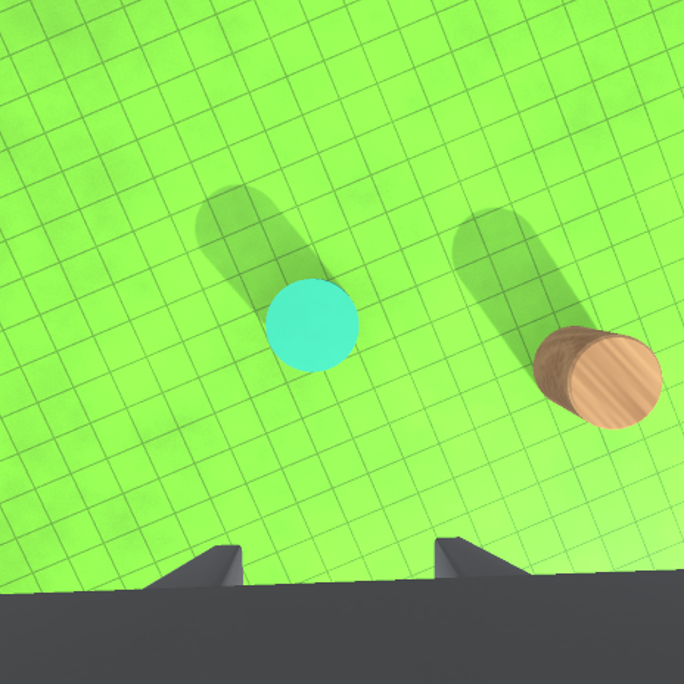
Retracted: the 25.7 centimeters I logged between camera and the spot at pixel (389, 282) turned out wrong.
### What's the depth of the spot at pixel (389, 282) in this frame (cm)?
32.4 centimeters.

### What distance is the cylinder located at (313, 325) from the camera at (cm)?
28.7 centimeters.

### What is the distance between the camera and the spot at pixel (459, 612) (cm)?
6.8 centimeters.

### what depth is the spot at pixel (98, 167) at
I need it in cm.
31.7 centimeters.

